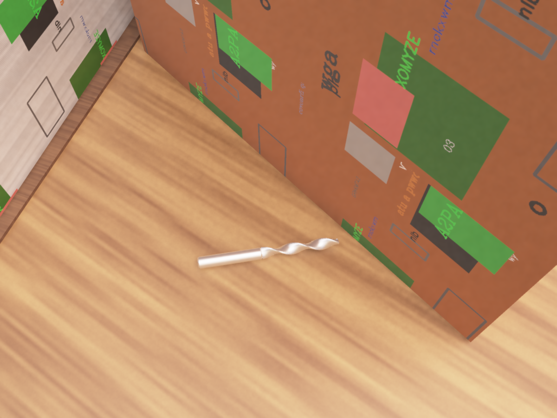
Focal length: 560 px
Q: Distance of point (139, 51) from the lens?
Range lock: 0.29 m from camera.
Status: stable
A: The distance from the camera to point (139, 51) is 0.29 m.
